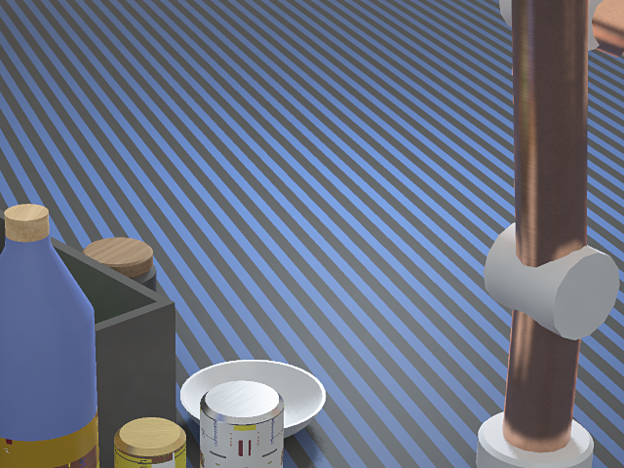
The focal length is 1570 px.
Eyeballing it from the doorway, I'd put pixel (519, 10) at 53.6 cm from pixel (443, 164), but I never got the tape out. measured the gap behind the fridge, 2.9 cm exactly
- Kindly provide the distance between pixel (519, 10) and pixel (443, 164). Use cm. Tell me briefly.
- Just about 88.9 cm.
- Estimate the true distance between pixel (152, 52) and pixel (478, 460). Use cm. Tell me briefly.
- 128.8 cm
